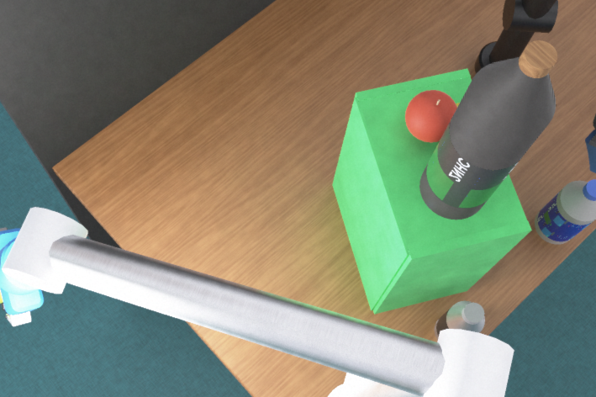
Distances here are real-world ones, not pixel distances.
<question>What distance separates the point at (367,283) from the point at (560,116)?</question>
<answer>Roughly 49.9 cm</answer>
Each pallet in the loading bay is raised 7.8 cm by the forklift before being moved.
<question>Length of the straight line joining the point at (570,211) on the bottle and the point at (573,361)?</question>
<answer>Roughly 113.4 cm</answer>
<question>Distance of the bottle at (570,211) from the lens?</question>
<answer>Roughly 116.4 cm</answer>
